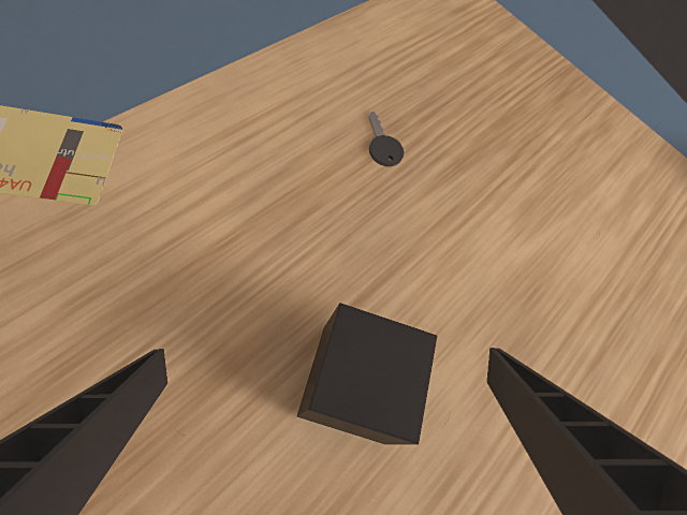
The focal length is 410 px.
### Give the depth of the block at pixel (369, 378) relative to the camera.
0.165 m

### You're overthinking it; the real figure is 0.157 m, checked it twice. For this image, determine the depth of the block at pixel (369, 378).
0.157 m

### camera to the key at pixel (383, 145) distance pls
0.257 m

